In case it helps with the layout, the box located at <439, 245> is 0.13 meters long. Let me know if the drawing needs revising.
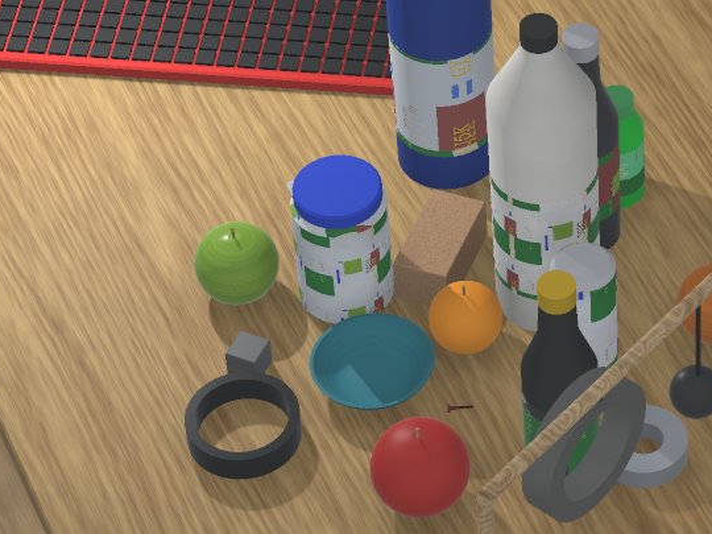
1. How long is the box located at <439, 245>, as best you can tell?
0.13 meters.
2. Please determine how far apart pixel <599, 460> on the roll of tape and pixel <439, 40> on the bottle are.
0.71 meters.
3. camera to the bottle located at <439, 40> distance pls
3.92 meters.
